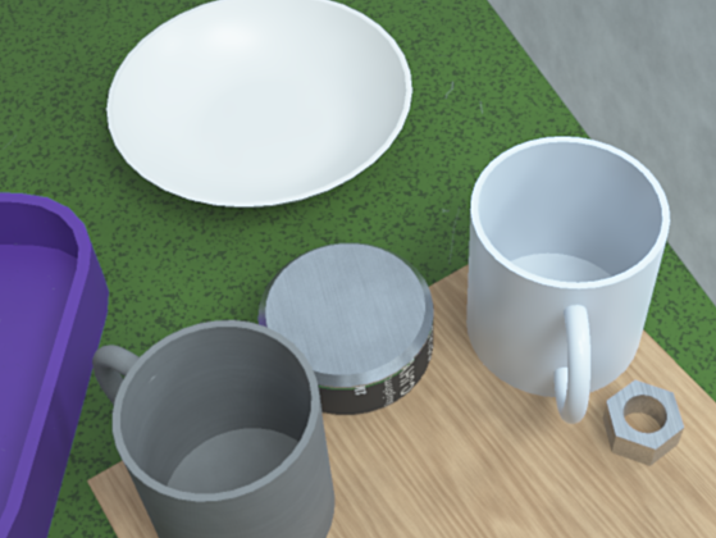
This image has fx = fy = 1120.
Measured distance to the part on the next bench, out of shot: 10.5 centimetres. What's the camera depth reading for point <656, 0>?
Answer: 119.2 centimetres.
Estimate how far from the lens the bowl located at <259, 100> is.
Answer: 67.7 centimetres.
